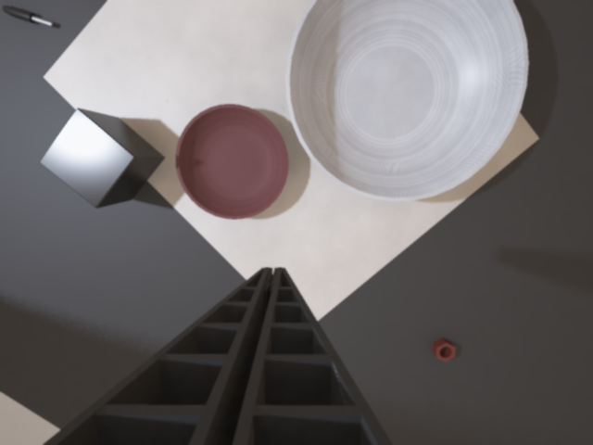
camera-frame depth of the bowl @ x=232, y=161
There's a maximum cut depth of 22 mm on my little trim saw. about 289 mm
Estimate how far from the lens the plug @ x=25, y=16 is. about 264 mm
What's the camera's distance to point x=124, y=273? about 318 mm
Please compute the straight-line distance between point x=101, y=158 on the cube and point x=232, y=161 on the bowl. about 104 mm
